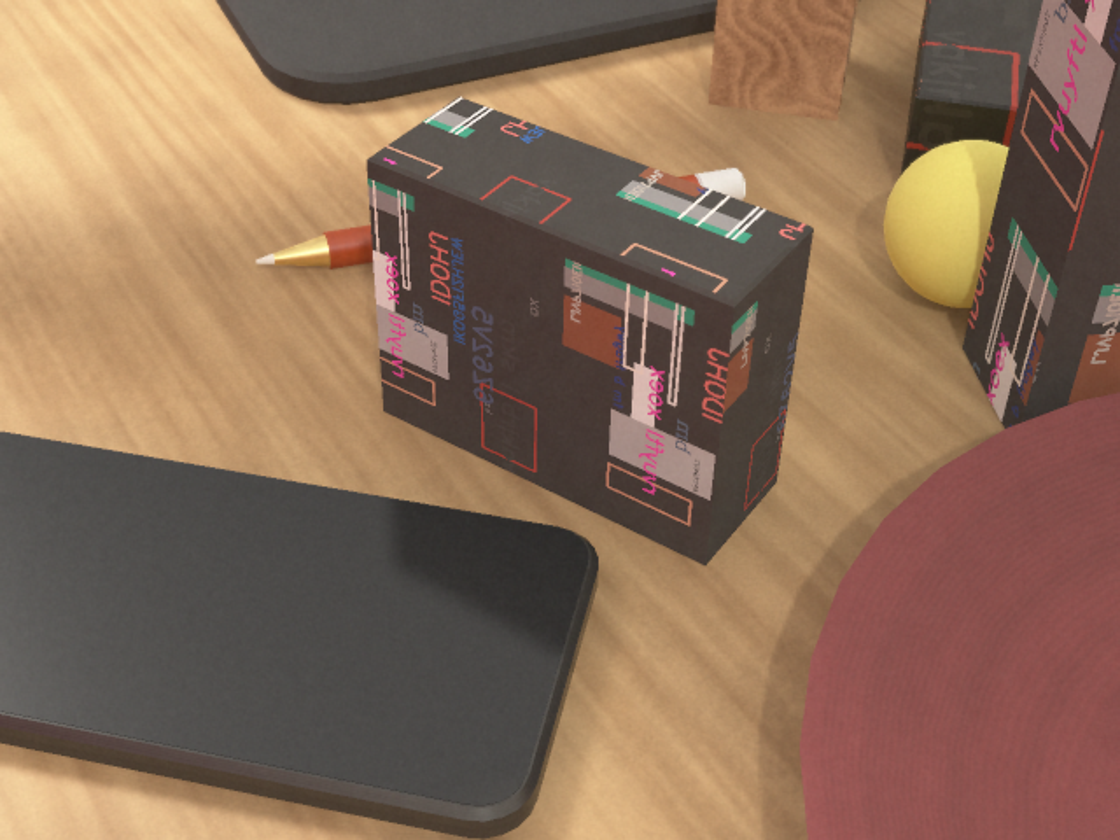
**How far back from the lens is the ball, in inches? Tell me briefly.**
It's 14.4 in away.

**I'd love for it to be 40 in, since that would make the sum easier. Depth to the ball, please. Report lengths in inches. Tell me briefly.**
The ball sits about 14.4 in away.

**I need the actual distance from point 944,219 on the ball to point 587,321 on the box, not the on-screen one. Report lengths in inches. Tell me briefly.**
Around 4.2 in.

